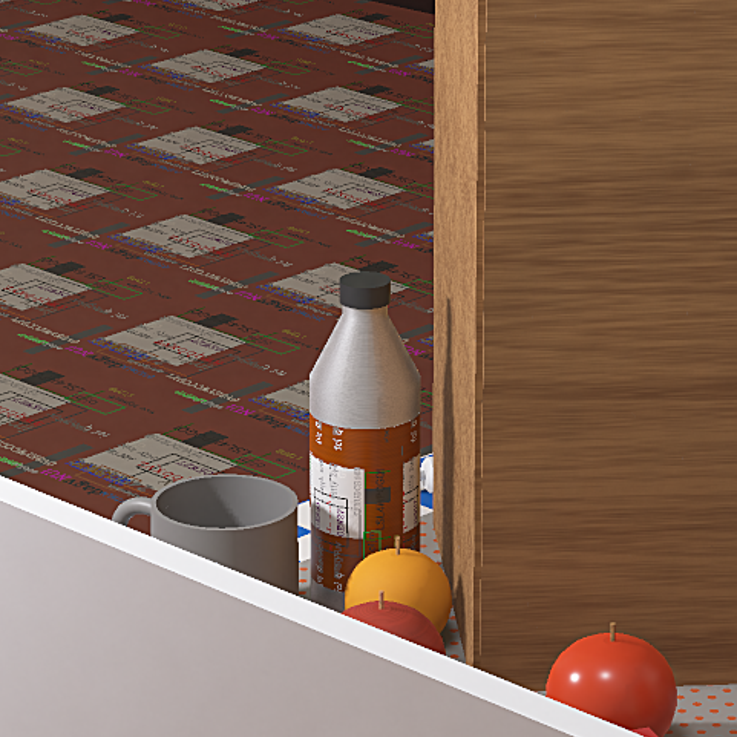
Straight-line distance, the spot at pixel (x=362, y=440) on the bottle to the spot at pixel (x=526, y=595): 0.15 meters.
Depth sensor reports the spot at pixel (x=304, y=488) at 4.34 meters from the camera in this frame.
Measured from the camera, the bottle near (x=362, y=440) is 2.15 meters away.
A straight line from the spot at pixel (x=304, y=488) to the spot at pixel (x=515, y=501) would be 2.29 meters long.
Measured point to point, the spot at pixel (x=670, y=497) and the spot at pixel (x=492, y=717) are 0.52 meters apart.
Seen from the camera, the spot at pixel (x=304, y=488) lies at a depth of 4.34 meters.
